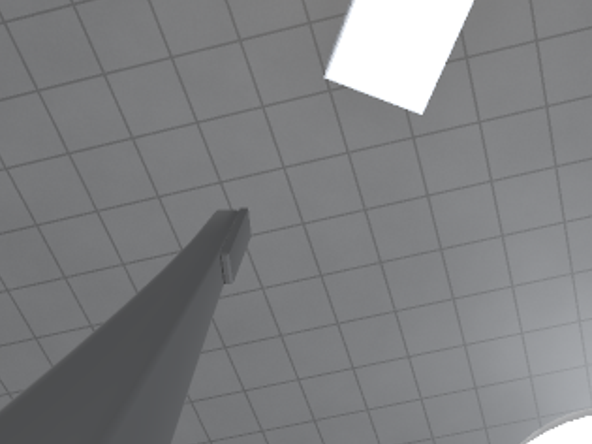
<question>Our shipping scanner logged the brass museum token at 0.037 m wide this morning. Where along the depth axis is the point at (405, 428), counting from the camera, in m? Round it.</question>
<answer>around 0.26 m</answer>
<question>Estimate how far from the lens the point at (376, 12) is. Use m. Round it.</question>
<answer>around 0.17 m</answer>
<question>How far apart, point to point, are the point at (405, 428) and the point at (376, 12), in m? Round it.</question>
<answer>around 0.17 m</answer>
